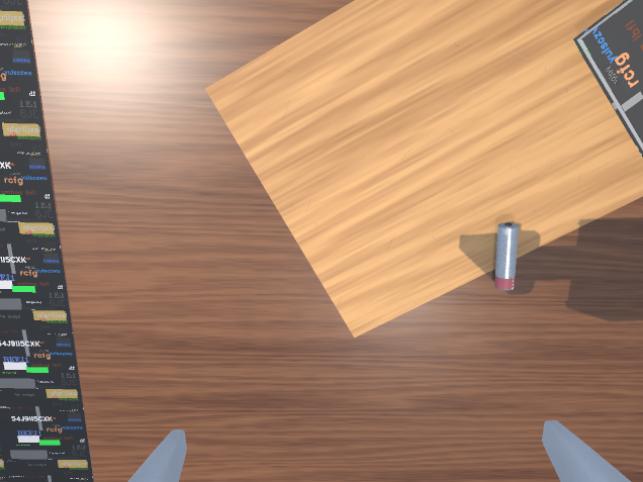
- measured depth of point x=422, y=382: 0.448 m.
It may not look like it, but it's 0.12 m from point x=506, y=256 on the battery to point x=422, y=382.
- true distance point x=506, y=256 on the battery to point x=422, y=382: 0.12 m.
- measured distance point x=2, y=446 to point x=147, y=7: 1.479 m.
